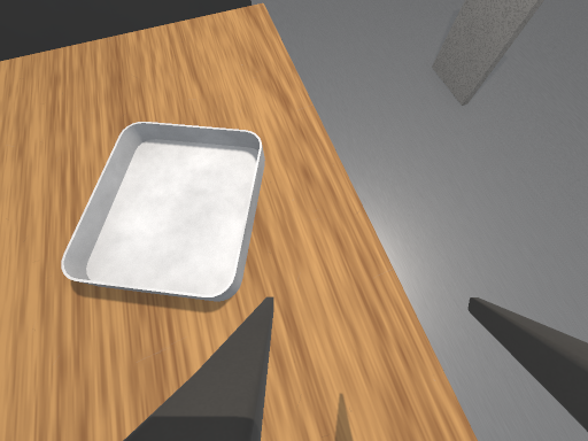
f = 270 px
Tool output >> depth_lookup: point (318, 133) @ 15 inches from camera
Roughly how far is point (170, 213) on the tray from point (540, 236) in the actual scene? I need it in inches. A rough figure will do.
58 inches
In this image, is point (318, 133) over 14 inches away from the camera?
yes
